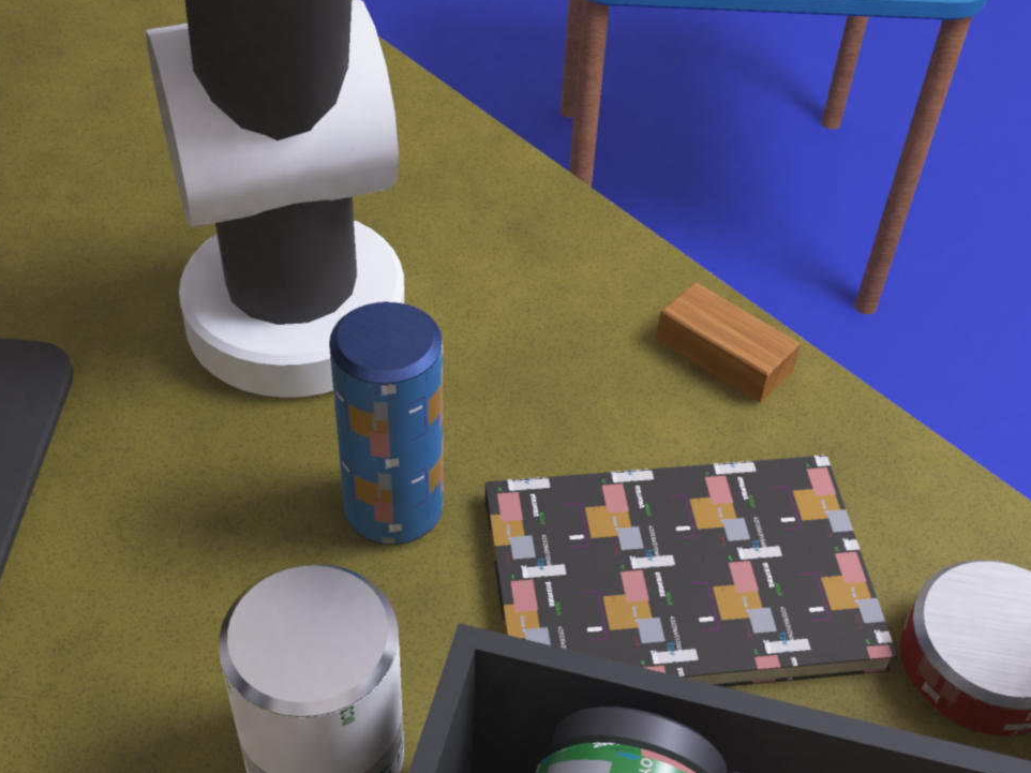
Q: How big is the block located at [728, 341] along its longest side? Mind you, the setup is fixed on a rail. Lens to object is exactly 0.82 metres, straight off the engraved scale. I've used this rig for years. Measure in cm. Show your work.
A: Distance from the camera ≈ 82.0 cm (given)
Endpoints: (667, 305), (786, 377)
Size in the image = sqrt((786 - 667)^2 + (377 - 305)^2) = 139 px
Focal length ≈ 1400 px
Physical size = distance from the camera * size in the image / focal length = 82.0 * 139 / 1400 = 8.1 cm
